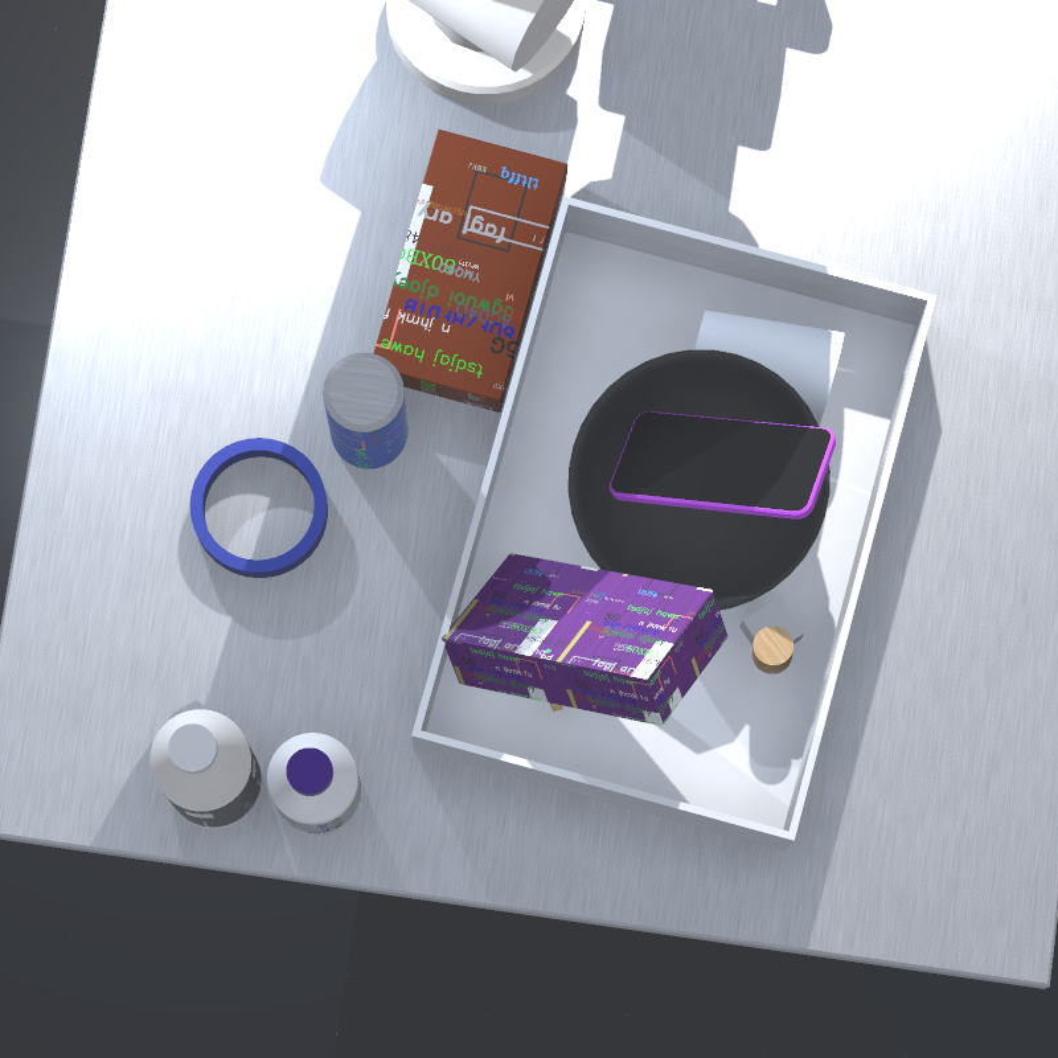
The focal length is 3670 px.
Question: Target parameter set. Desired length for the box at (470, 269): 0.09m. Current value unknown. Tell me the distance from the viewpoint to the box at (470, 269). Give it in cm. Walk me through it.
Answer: Real span ~ 17.9 cm
Opposite edges: (433, 395), (503, 147)
Apparent span = sqrt((503 - 433)**2 + (395 - 147)**2) = 258 px
Depth = focal length * real span / apparent span = 3670 * 17.9 / 258 = 254.6 cm
